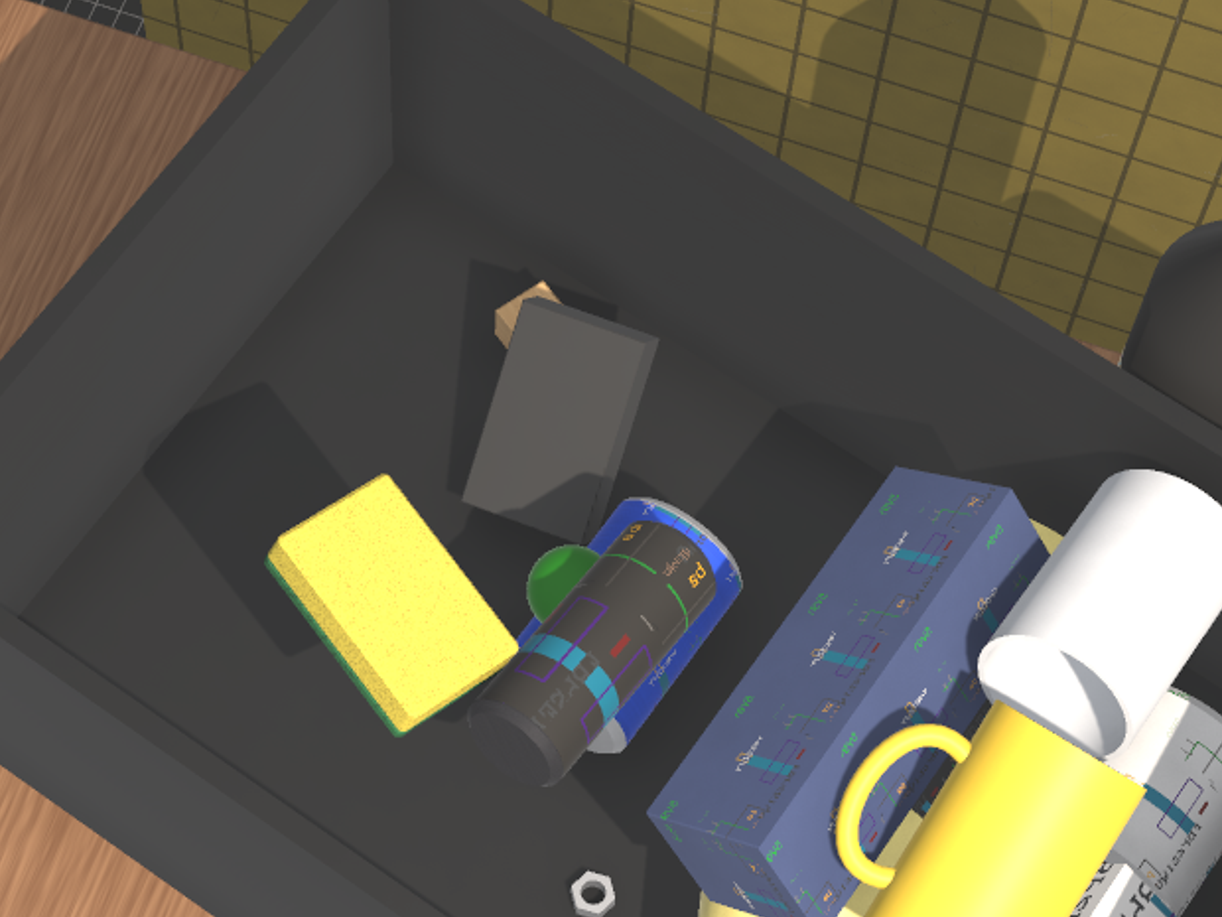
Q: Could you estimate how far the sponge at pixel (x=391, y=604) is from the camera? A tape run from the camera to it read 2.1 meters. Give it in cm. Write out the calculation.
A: Distance from the camera = 210.0 cm, as given
Answer: 210.0 cm
